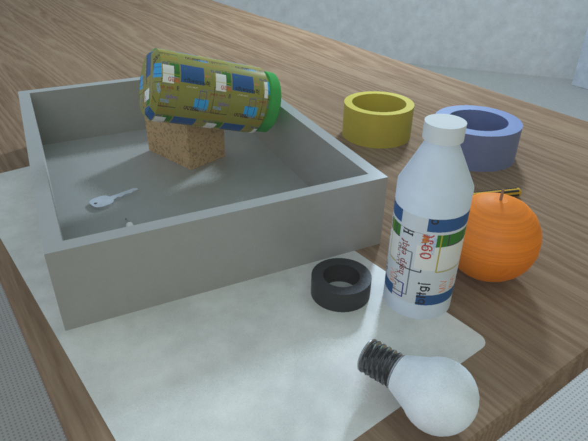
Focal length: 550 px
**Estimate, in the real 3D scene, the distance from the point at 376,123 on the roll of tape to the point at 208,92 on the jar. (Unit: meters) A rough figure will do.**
0.25 m

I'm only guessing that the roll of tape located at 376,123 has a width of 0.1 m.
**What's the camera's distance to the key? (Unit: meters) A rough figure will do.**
0.6 m

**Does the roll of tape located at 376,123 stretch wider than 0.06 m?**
Yes

